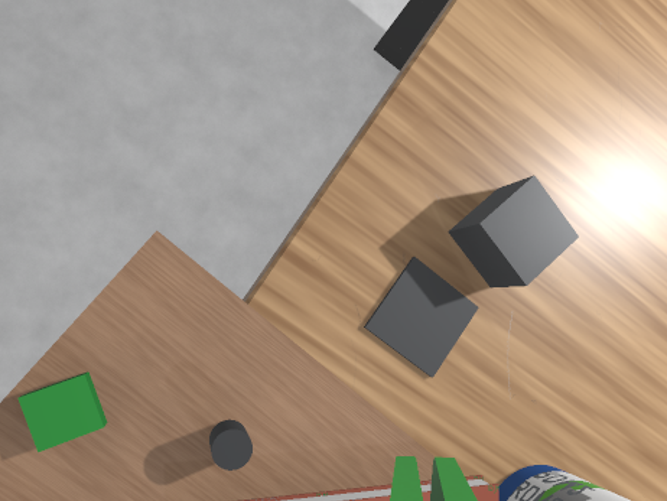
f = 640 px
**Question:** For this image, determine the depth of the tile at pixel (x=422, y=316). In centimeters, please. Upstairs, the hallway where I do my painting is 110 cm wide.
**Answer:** Close to 34.7 centimeters.

